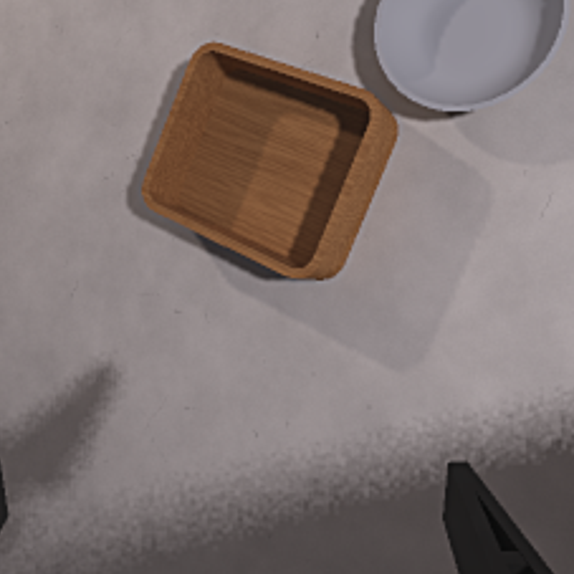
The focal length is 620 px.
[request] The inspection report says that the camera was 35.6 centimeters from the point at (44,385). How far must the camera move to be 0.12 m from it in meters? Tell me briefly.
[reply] It works out to 0.236 m.
